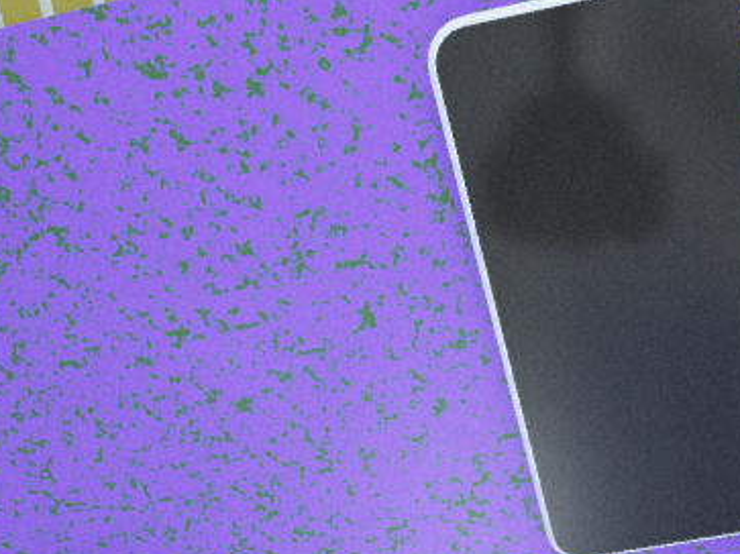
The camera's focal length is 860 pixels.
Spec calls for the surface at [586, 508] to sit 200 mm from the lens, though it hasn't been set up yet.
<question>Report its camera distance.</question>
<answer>238 mm</answer>
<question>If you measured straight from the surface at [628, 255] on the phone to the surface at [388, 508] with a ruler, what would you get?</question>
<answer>108 mm</answer>
